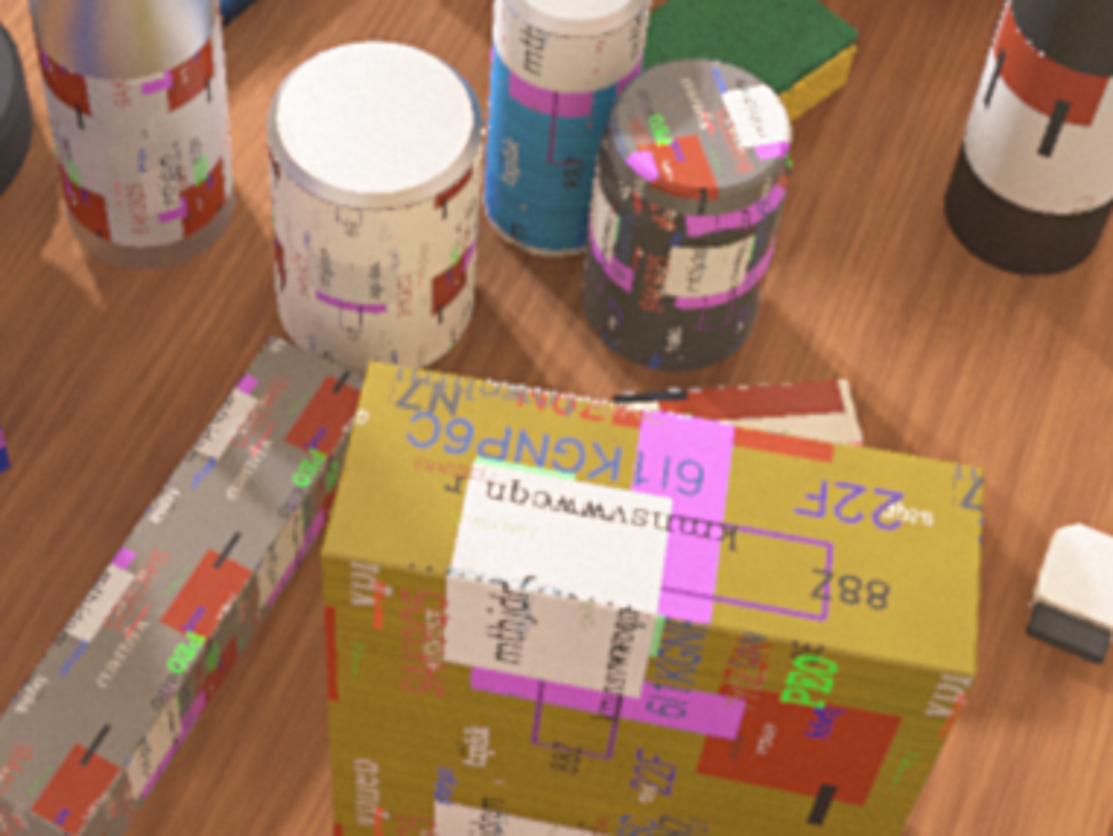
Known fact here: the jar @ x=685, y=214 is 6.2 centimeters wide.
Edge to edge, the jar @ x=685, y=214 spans 6.2 centimeters.
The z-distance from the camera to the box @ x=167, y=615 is 70 centimeters.
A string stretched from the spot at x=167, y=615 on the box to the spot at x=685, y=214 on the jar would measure 21.6 centimeters.
